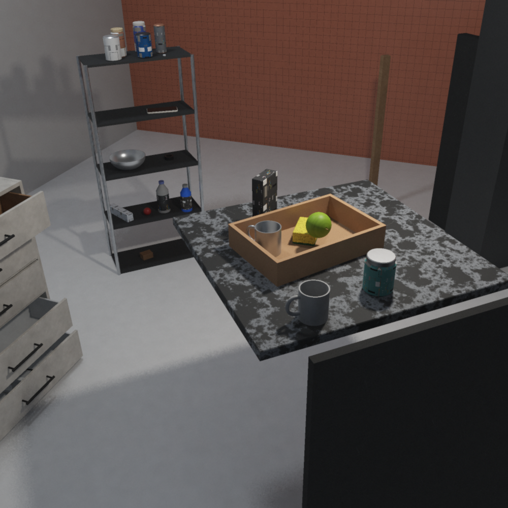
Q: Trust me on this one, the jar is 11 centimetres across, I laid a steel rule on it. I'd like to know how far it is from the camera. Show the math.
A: Real span ≈ 11.0 cm (your figure)
Edge pixels: (364, 270), (394, 274)
Apparent span = √((394 − 364)² + (274 − 270)²) = 30 px
Focal length ≈ 570 px
Distance = focal length × real span / apparent span = 570 × 11.0 / 30 = 209.0 cm
